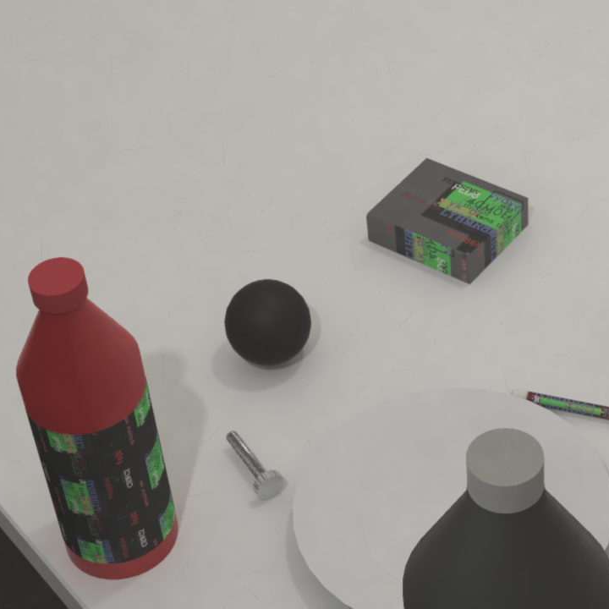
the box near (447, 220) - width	9 centimeters
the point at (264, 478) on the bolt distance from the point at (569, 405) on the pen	20 centimeters
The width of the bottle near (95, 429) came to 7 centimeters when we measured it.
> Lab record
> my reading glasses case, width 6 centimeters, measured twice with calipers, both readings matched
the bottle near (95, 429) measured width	7 centimeters
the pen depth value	117 centimeters
